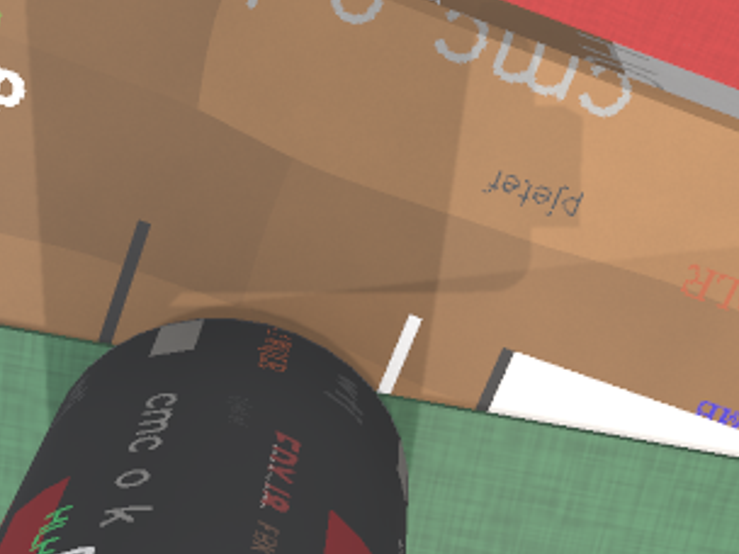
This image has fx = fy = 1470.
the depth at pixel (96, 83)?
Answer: Roughly 276 mm.
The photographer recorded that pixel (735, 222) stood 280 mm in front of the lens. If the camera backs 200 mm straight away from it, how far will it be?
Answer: 480 mm.
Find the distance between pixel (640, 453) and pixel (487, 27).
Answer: Roughly 94 mm.
